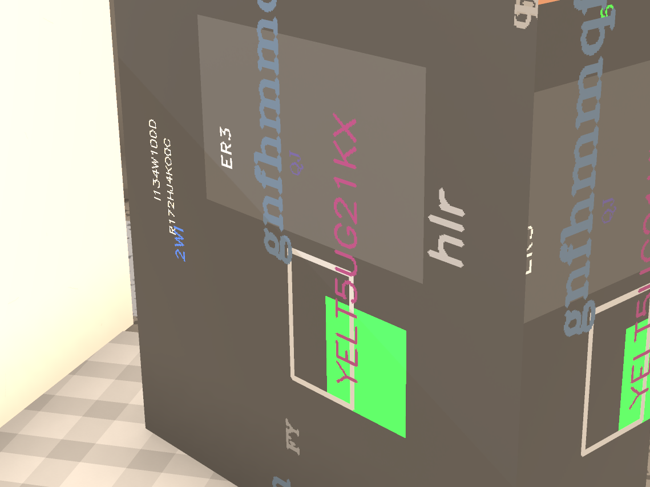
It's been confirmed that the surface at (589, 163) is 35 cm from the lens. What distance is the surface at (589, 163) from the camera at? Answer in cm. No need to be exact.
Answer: 35 cm
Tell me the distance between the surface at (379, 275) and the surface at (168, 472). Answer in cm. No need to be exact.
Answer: 15 cm
